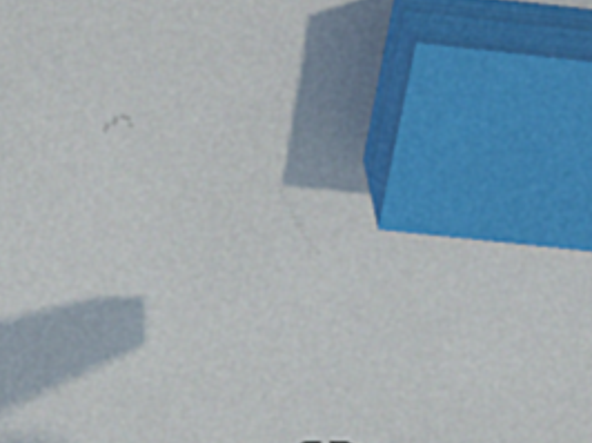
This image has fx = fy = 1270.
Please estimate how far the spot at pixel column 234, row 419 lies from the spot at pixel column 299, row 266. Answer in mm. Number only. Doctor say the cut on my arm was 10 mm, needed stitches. 27
